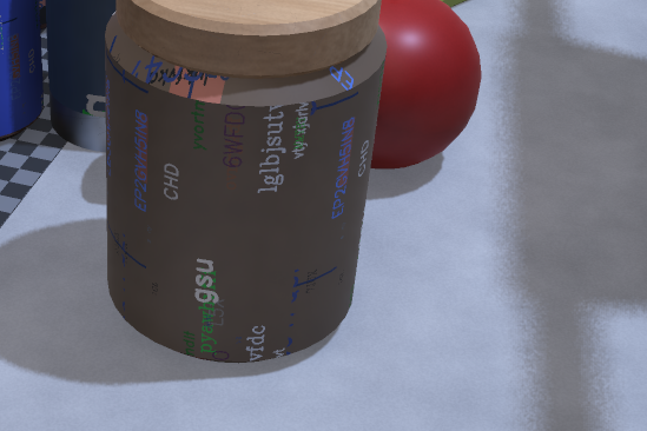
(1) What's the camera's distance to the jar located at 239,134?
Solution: 31.4 centimeters
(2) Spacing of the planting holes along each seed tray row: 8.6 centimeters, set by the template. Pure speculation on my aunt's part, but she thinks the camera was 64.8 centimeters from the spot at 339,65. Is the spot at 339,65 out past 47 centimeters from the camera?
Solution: Nope
